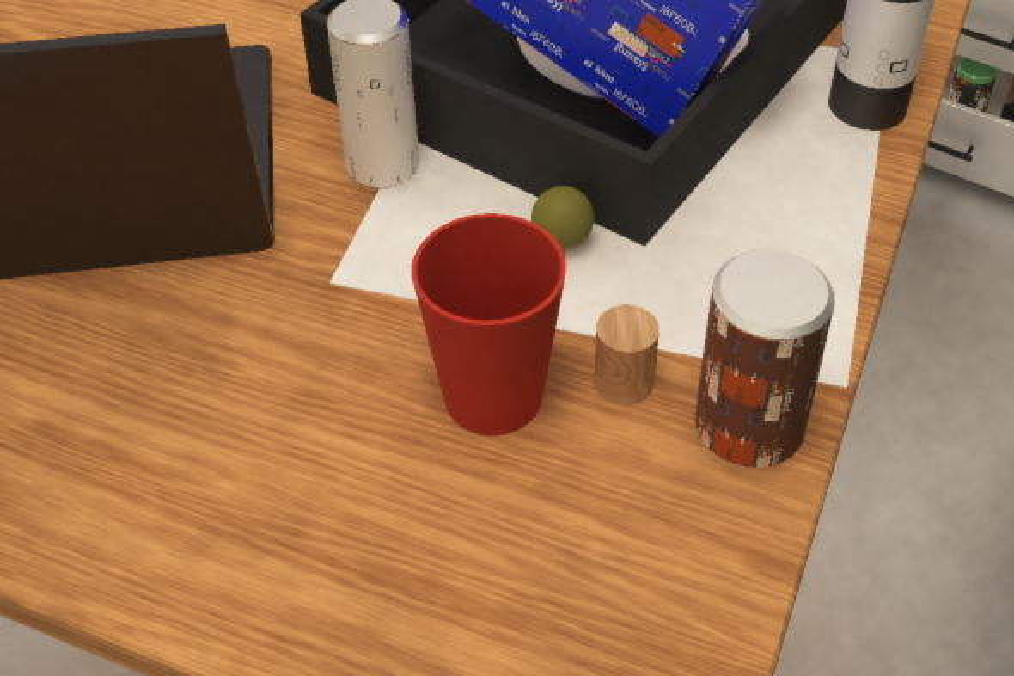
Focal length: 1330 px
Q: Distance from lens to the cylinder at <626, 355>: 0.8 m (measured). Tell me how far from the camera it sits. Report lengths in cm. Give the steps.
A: Depth ≈ 80.0 cm (given)
There's nothing to calculate: the depth is 80.0 cm.
